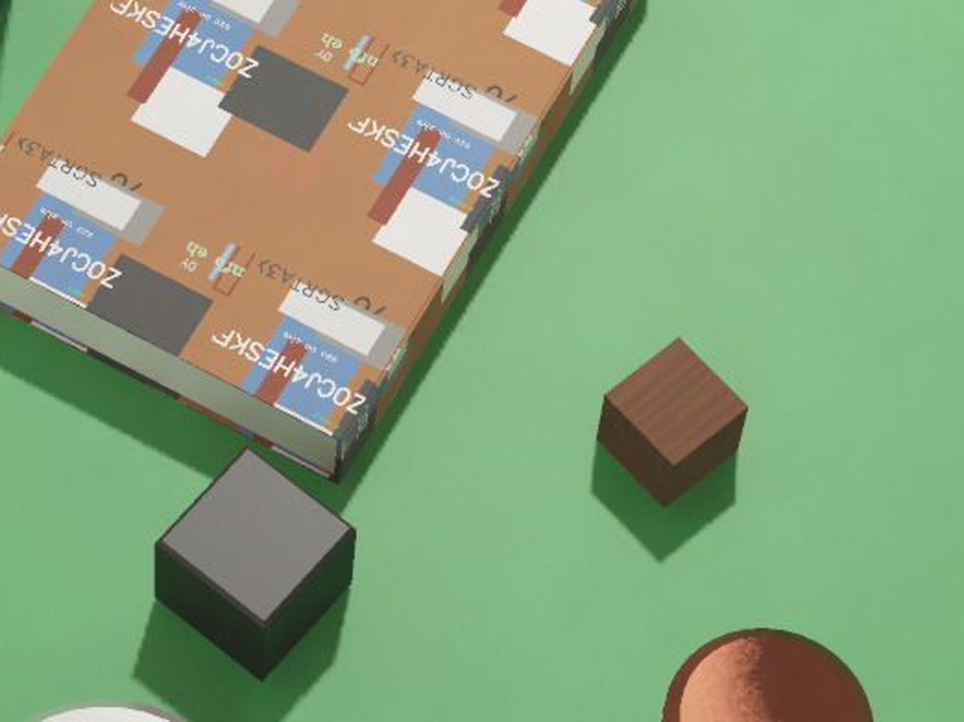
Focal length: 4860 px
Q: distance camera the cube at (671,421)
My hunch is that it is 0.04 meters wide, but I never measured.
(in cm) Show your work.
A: True size ≈ 3.8 cm
Edge pixels: (625, 468), (717, 375)
Size in pixels = √((717 - 625)² + (468 - 375)²) = 131 px
Distance from the camera = focal length × true size / size in pixels = 4860 × 3.8 / 131 = 141.0 cm
